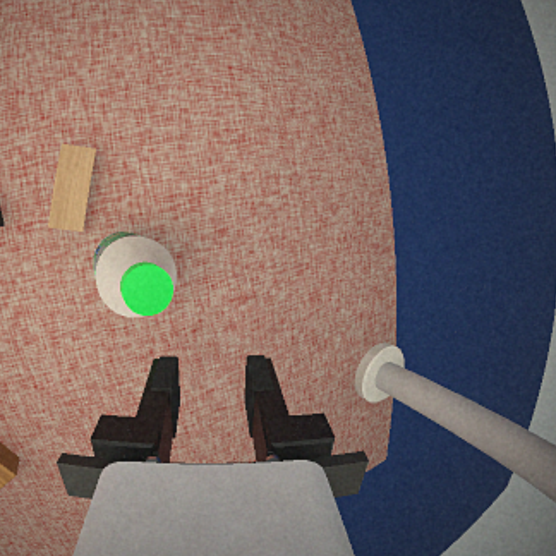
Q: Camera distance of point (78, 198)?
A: 269 millimetres
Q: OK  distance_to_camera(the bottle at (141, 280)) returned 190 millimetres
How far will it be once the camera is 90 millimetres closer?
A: 100 millimetres
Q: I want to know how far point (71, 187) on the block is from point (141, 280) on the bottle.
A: 148 millimetres
